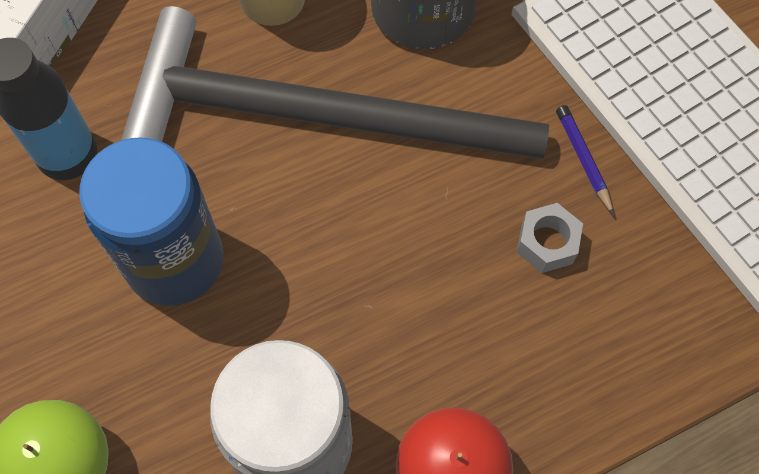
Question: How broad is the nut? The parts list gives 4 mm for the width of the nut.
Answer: That 4 mm doesn't fit this picture. I'd estimate 4 cm.

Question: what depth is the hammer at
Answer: 67.7 cm

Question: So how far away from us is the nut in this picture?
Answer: 65.9 cm

